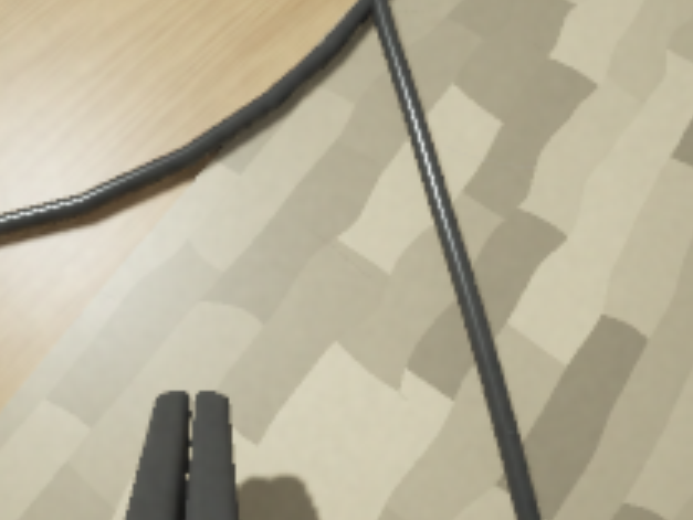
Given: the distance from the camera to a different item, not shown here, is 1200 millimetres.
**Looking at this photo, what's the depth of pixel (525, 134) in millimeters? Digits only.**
172

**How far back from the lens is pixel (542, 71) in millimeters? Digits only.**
179

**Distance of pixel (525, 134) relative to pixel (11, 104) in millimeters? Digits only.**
130

